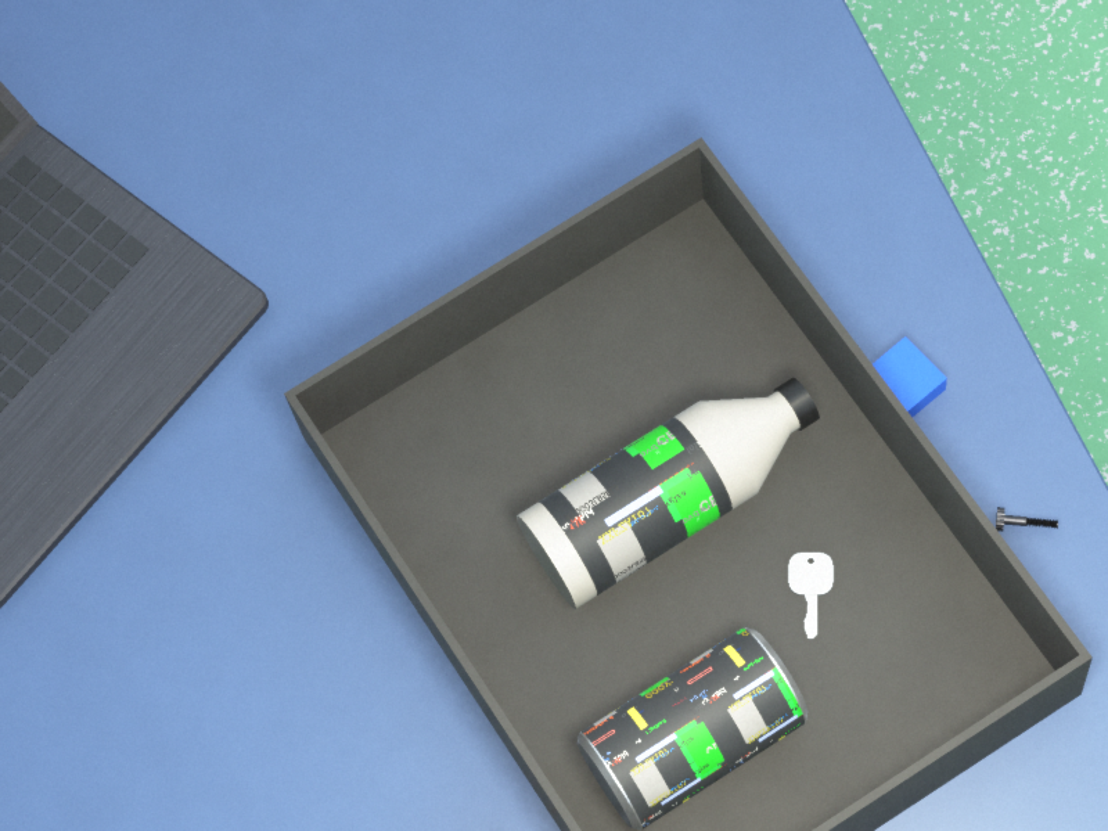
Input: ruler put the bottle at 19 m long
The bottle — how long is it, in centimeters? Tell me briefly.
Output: About 19 centimeters, going by the photo. Is 19 m a typo?
